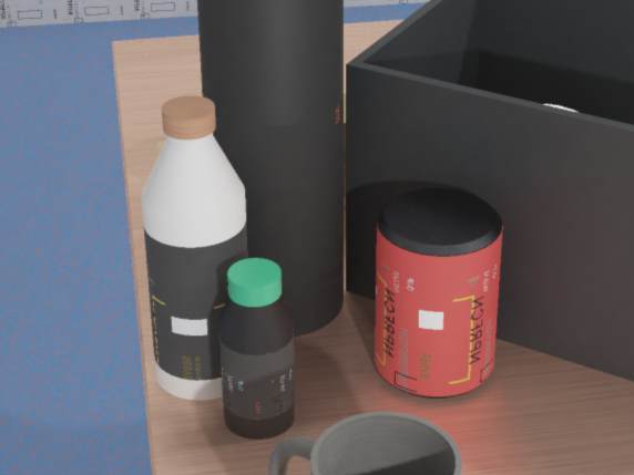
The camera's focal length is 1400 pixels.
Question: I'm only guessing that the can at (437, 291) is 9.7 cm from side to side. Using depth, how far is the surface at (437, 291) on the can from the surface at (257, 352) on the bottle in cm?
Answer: Roughly 11 cm.

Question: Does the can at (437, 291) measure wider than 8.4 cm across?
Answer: No.

